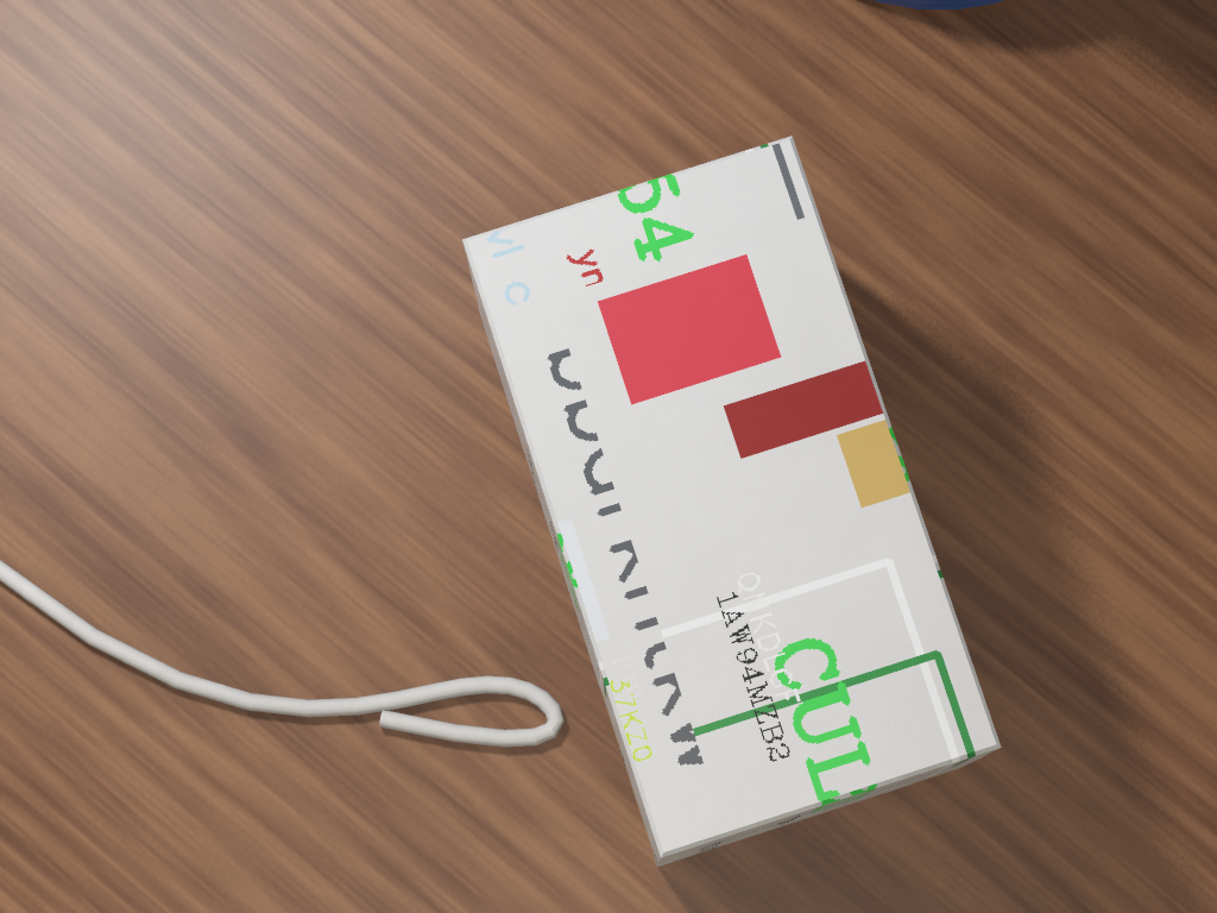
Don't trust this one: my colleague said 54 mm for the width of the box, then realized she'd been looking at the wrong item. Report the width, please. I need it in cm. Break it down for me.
Distance: about 56.4 cm
Edges: (558, 553), (896, 444)
Span in the image = sqrt((896 - 558)^2 + (553 - 444)^2) = 355 px
Focal length: about 2940 px
Real span = distance * span in the image / focal length = 56.4 * 355 / 2940 = 6.8 cm
